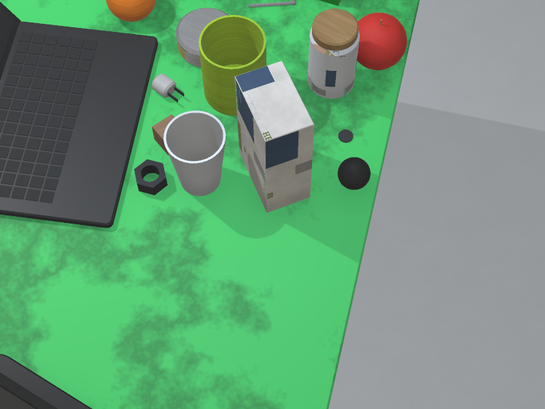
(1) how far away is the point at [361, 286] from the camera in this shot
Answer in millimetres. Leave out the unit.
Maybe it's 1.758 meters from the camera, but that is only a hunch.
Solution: 1893
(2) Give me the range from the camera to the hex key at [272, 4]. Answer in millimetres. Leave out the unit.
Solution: 1419
